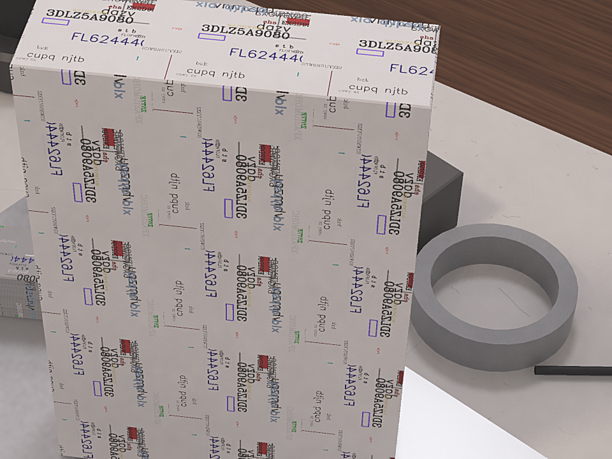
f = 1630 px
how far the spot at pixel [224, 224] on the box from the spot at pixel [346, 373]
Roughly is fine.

about 11 cm

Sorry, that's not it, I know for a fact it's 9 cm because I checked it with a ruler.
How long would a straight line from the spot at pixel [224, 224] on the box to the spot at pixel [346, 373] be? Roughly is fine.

9 cm

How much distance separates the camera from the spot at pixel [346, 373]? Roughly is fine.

about 65 cm

